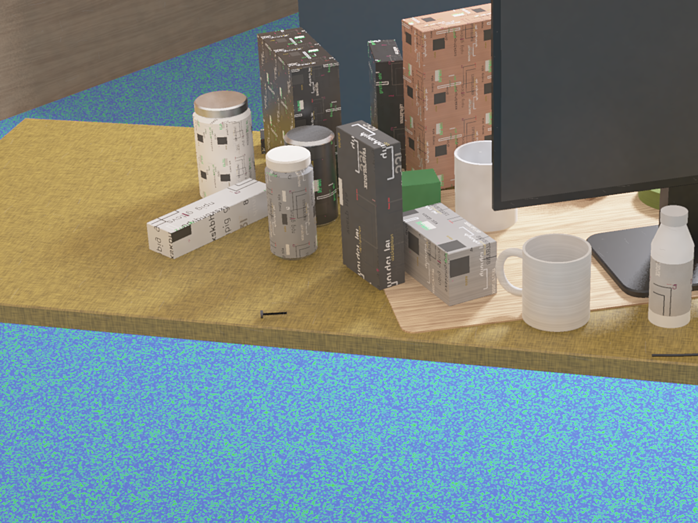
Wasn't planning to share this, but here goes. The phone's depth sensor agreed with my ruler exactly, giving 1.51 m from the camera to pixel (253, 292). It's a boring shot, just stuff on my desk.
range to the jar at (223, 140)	1.66 m
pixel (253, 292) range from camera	1.51 m
